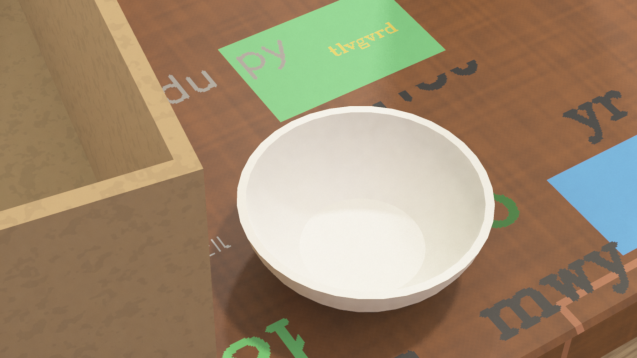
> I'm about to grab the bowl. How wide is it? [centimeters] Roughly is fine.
9
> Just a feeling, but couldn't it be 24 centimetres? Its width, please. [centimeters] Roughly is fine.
9
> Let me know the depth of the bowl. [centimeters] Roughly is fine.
47
